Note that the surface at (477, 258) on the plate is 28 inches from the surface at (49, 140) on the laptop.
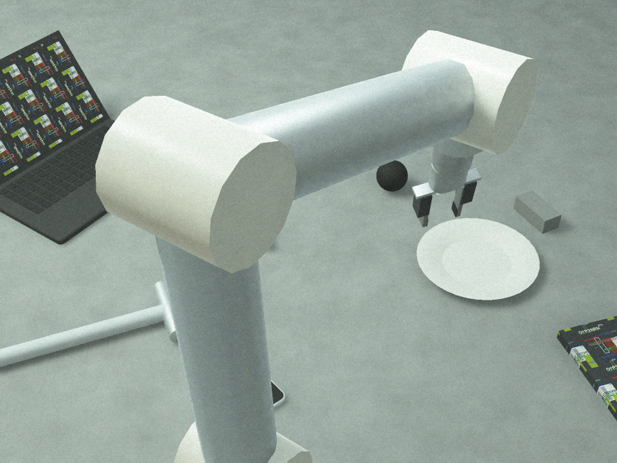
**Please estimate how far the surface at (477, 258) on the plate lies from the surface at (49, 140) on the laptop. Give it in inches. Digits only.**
28

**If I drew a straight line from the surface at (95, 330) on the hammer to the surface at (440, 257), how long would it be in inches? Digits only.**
19

